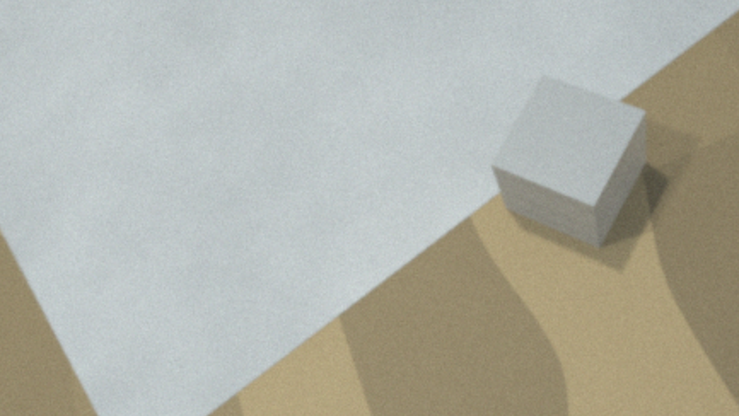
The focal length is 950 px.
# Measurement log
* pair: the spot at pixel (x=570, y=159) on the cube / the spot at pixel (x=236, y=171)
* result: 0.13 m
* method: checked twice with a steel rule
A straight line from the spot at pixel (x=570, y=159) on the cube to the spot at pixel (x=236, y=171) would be 0.13 m long.
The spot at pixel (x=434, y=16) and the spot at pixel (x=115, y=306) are 0.16 m apart.
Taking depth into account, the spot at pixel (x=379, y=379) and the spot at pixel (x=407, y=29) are 0.13 m apart.
